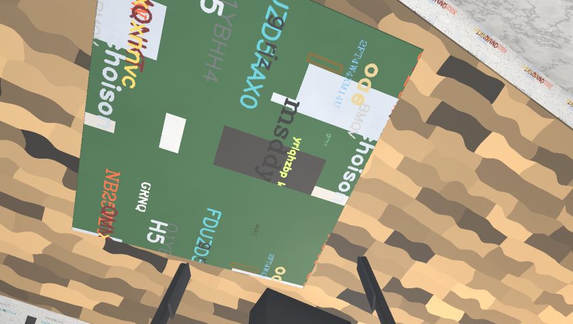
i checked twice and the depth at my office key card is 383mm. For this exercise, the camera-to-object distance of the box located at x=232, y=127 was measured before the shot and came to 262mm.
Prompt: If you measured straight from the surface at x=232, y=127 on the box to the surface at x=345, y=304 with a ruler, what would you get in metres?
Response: Around 0.382 metres

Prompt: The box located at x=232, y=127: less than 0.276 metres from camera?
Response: Yes

